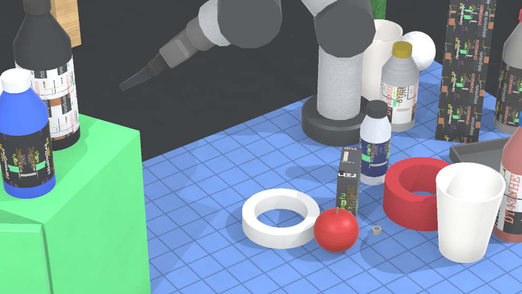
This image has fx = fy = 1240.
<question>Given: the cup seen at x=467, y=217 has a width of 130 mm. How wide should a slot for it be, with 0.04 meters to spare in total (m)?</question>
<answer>0.17 meters</answer>
